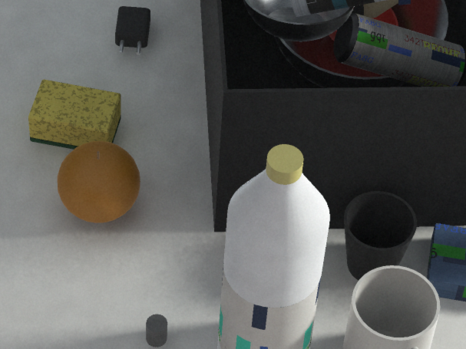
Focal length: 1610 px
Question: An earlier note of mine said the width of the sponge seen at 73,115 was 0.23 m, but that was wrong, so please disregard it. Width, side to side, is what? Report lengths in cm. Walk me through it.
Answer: Distance ≈ 168.3 cm
Endpoints: (30, 109), (118, 125)
Span in the image = √((118 − 30)² + (125 − 109)²) = 89 px
Real span = distance × span in the image / focal length = 168.3 × 89 / 1610 = 9.3 cm
